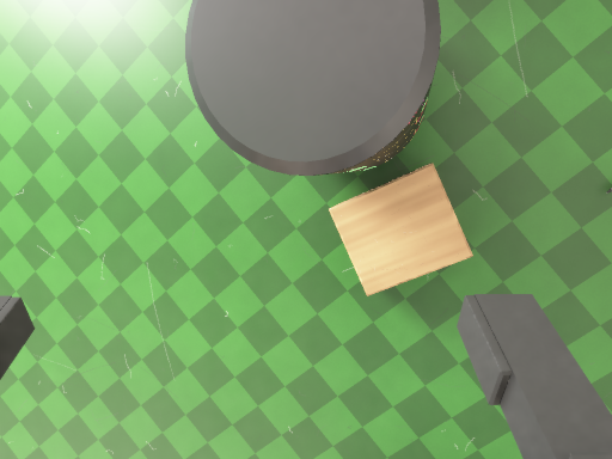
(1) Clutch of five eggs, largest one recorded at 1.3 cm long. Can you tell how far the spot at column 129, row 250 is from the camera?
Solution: Depth: 27.1 cm.
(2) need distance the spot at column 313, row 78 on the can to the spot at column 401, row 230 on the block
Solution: Looks like 10.4 cm.
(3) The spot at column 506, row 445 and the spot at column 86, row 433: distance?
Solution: Close to 25.9 cm.
